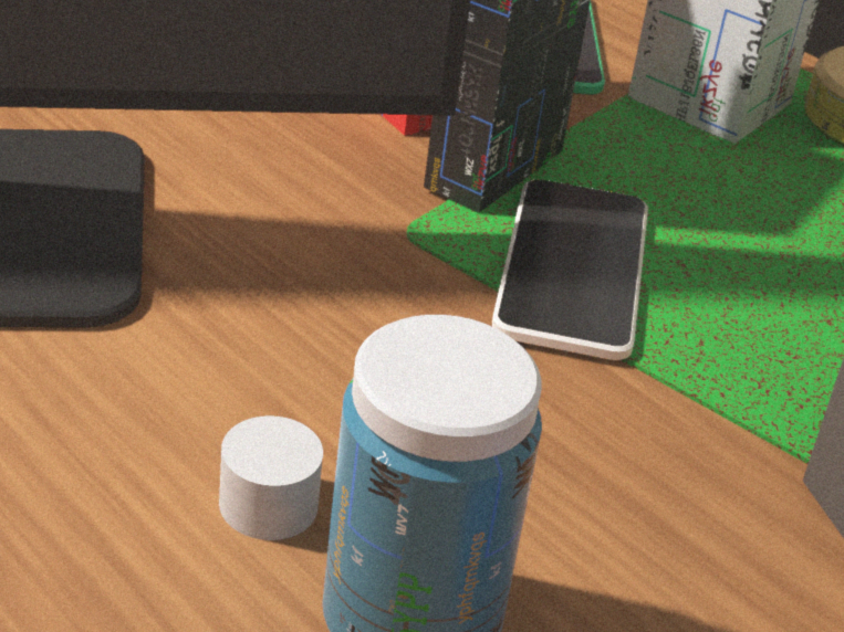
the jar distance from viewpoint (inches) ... 20.7
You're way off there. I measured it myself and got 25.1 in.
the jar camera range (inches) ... 25.1
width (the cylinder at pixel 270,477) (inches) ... 1.9
